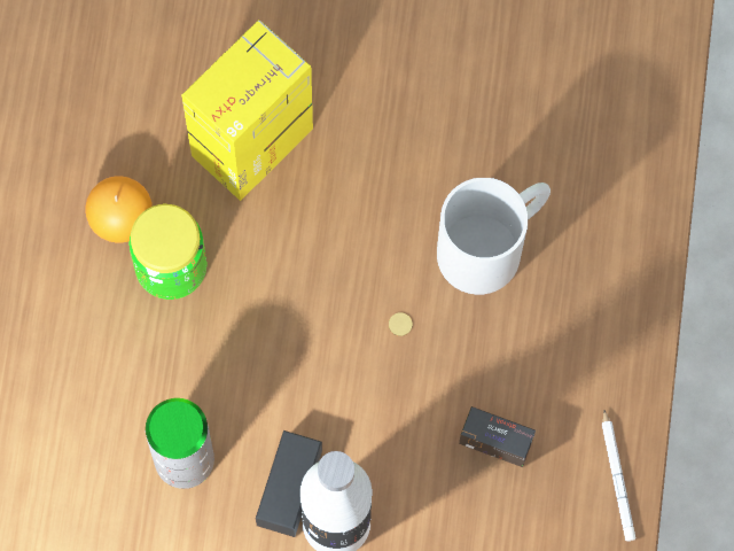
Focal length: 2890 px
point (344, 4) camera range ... 8.8 feet
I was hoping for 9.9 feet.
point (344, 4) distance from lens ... 8.8 feet
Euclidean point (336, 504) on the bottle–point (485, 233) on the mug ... 1.2 feet
